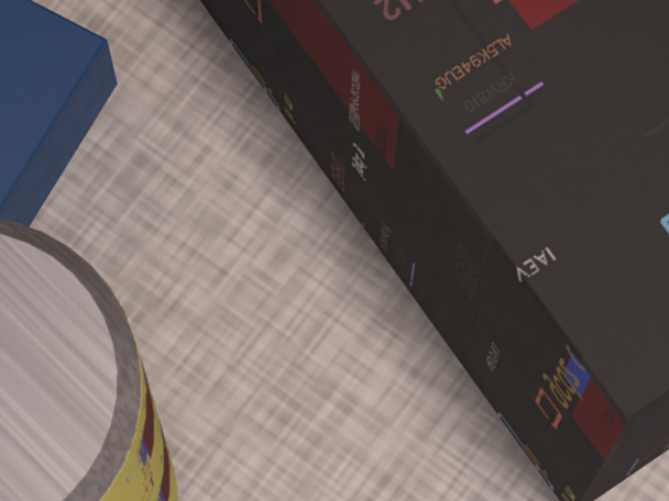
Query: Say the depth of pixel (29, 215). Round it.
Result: 0.54m.
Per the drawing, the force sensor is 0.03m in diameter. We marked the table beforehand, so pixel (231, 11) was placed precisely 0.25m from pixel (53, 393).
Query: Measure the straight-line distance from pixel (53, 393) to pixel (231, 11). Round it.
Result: 0.25m.
